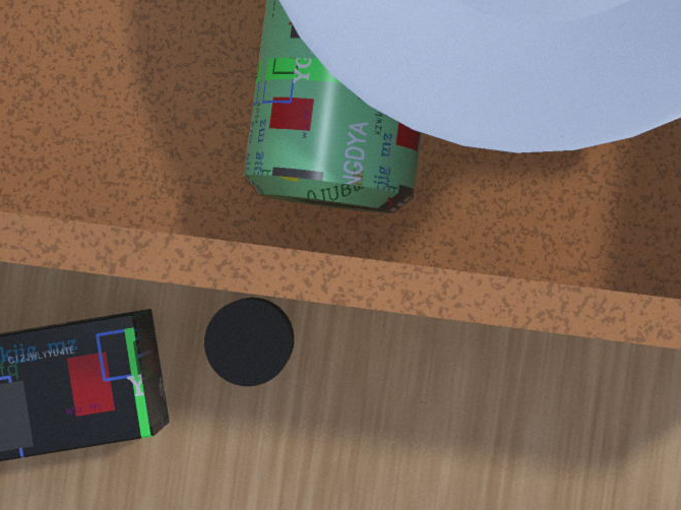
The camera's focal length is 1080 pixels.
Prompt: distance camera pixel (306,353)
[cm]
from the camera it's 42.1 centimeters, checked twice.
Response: 42.1

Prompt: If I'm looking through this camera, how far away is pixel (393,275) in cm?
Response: 30.1

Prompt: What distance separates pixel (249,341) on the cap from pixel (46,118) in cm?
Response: 11.9

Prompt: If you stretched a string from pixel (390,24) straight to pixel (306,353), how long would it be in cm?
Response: 14.4

